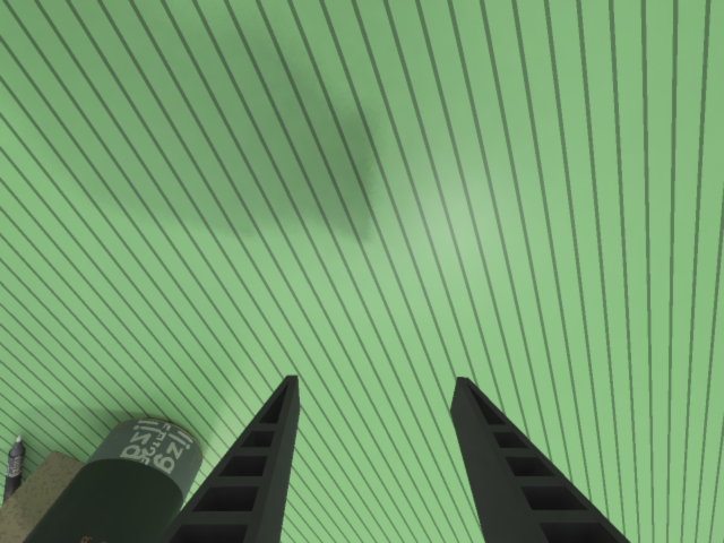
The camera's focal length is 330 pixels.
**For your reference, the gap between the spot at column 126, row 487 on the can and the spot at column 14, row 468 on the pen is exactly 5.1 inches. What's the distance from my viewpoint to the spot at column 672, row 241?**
6.3 inches from the camera.

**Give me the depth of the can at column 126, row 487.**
It's 7 inches away.

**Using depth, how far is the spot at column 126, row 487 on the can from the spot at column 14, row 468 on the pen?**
5.1 inches

